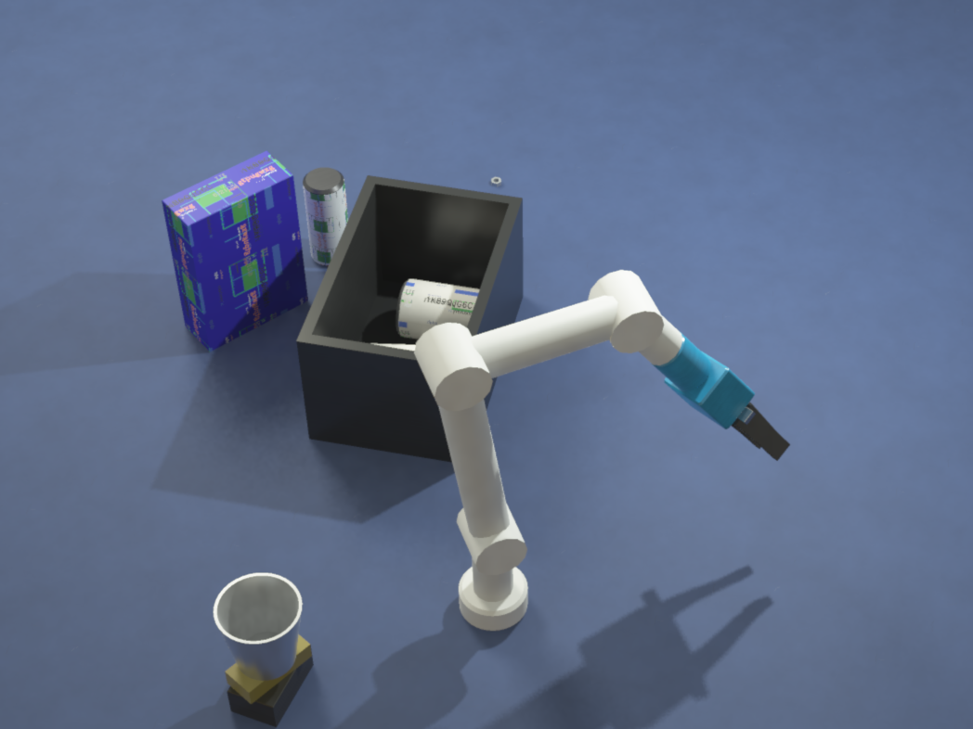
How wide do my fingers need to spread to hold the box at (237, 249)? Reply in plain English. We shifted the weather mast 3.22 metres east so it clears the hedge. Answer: Somewhere near 0.16 metres.
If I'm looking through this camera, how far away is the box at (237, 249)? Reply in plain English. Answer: Approximately 2.35 metres.
